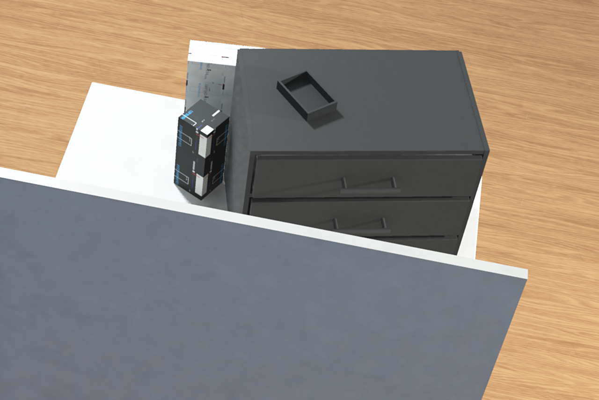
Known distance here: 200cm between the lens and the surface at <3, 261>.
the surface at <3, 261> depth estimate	200cm.
